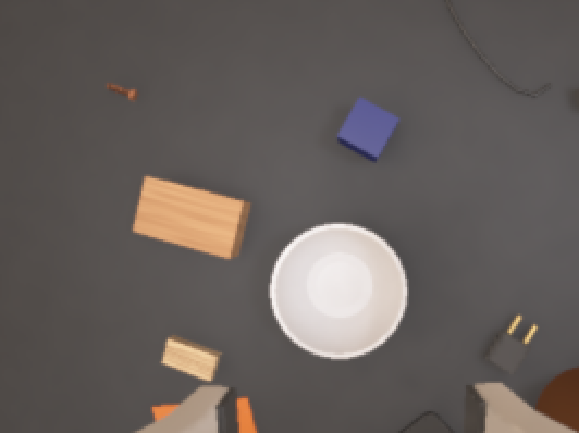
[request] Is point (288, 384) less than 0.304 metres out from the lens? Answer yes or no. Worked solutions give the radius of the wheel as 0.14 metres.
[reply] No
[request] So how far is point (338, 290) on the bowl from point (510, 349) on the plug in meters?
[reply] 0.161
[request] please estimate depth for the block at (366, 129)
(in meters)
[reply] 0.375
